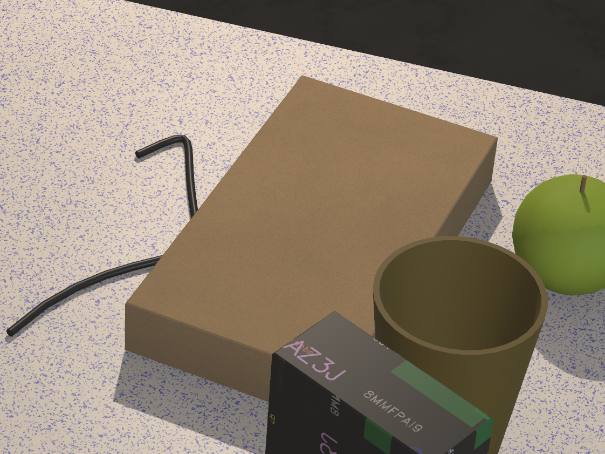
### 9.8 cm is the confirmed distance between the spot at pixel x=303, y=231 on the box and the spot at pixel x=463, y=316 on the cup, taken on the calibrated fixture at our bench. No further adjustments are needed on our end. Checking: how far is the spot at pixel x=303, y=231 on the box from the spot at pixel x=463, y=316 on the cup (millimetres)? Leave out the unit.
98

